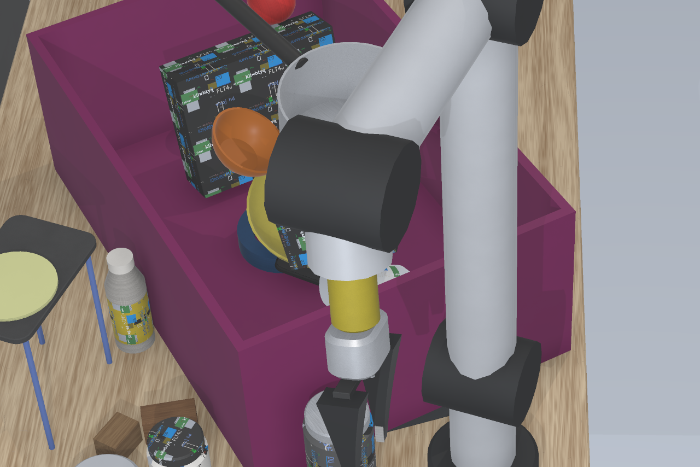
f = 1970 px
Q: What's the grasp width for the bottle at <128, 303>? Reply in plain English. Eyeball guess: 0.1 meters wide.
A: Edge to edge, the bottle at <128, 303> spans 0.05 meters.
